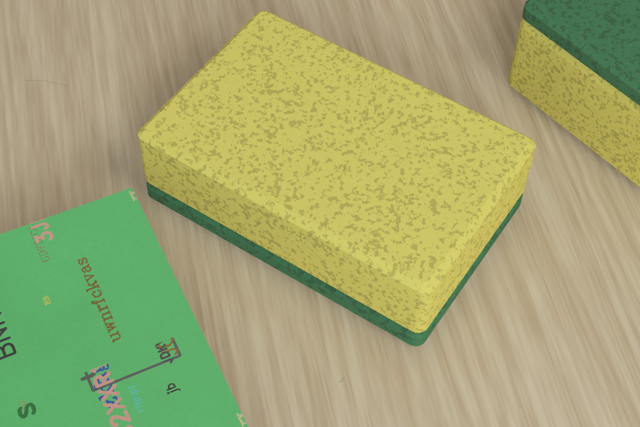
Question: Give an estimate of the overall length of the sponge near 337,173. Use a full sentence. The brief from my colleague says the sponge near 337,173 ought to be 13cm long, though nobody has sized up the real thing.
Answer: The span of the sponge near 337,173 along its longest direction is 9.6cm.

